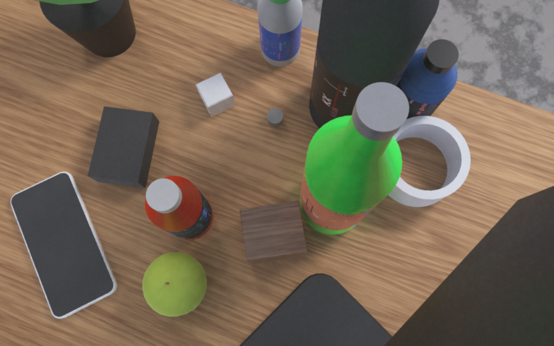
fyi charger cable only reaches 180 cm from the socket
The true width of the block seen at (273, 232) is 6.1 cm.
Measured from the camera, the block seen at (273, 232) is 49.3 cm away.
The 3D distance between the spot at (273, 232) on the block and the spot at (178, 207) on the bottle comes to 10.2 cm.
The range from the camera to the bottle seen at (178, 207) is 45 cm.
